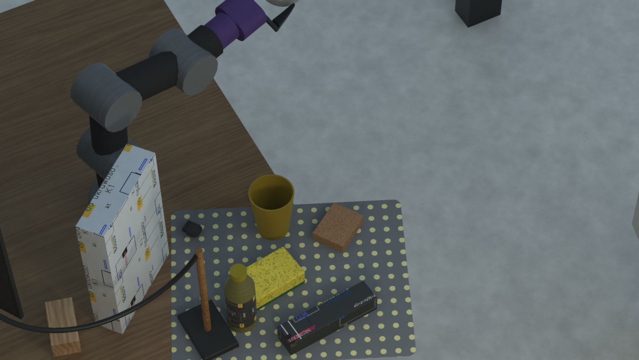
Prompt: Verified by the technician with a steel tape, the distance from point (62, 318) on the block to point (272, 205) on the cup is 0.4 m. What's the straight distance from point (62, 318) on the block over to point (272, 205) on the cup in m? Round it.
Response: 0.4

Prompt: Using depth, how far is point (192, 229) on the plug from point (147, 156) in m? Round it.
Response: 0.3

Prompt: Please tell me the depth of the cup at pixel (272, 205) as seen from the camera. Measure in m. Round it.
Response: 2.9

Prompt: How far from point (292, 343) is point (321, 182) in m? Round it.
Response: 1.3

